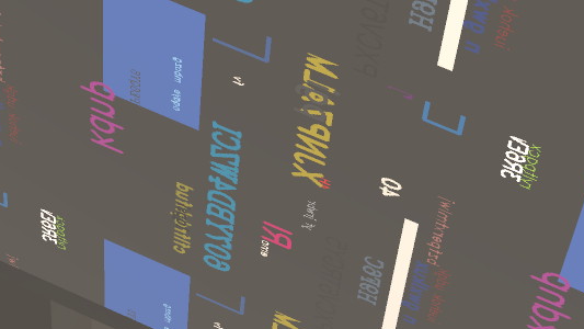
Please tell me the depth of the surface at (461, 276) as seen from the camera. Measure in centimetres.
The surface at (461, 276) has a depth from the camera of 51.6 cm.
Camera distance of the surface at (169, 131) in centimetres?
The range from the camera to the surface at (169, 131) is 52.1 cm.
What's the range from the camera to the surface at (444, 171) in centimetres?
The depth at the surface at (444, 171) is 48.5 cm.
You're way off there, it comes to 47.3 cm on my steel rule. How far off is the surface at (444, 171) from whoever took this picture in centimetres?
The z-distance from the camera to the surface at (444, 171) is 47.3 cm.
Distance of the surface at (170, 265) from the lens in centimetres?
Along the camera's viewing axis, the surface at (170, 265) is 55.8 cm out.
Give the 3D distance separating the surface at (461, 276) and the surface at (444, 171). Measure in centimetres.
Straight-line distance, the surface at (461, 276) to the surface at (444, 171): 3.9 cm.
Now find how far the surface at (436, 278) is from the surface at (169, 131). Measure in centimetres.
Taking depth into account, the surface at (169, 131) and the surface at (436, 278) are 6.9 cm apart.
